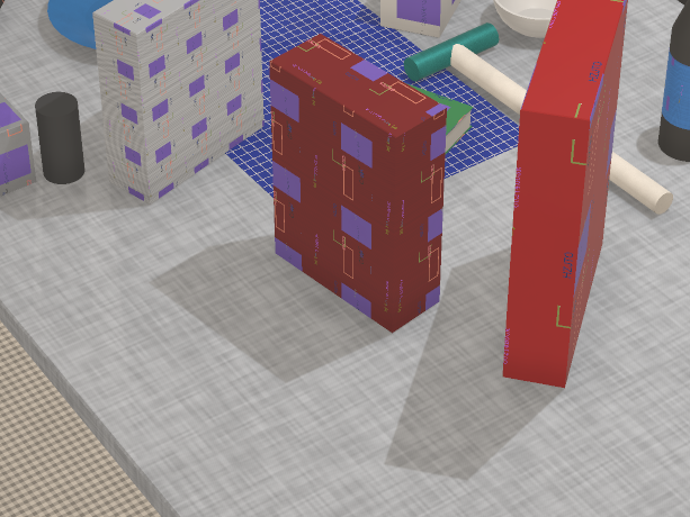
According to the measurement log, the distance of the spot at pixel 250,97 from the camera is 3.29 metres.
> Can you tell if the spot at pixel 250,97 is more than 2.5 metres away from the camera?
yes
